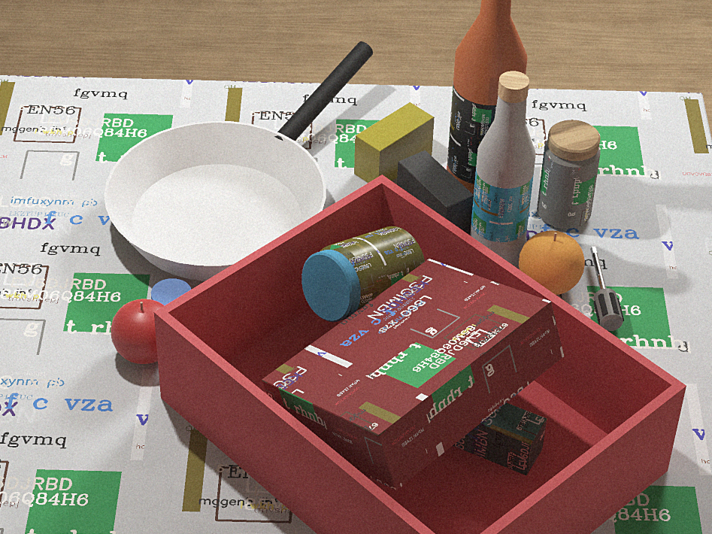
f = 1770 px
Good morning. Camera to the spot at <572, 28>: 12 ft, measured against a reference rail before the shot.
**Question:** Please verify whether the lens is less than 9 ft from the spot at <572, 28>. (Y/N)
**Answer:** N

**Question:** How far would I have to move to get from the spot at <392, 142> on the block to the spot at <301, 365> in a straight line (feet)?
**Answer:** It comes to 1.4 ft.

